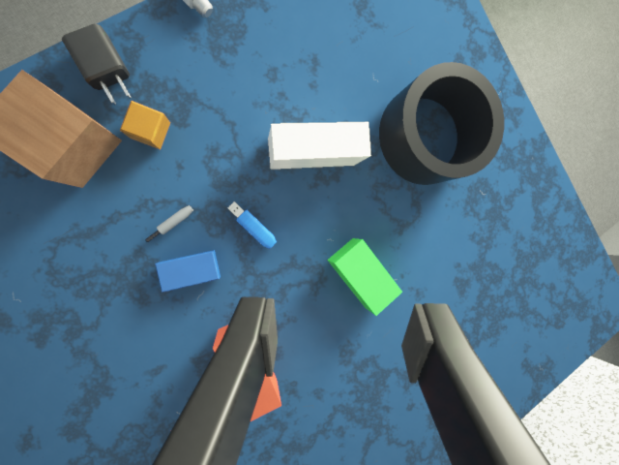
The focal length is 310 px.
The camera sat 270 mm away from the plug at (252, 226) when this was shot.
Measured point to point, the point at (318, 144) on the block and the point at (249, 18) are 139 mm apart.
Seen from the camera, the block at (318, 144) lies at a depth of 248 mm.
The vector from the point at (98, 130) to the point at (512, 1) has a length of 1436 mm.
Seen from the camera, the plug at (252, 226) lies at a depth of 270 mm.
